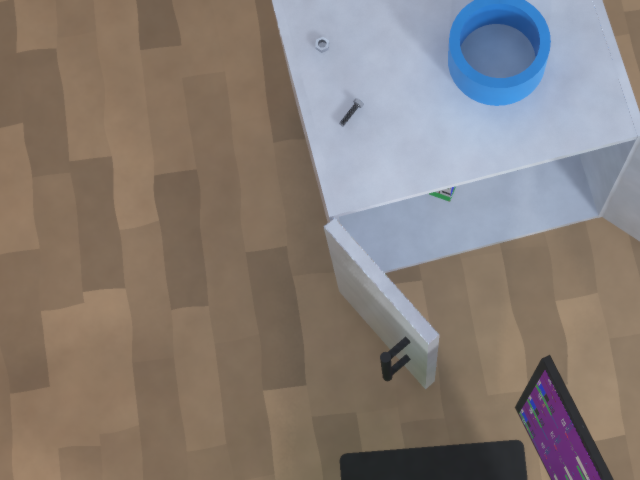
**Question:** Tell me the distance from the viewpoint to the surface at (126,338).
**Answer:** 1.59 meters

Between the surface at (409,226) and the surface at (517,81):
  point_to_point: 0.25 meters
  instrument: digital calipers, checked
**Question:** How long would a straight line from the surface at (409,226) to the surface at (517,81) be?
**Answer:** 0.25 meters

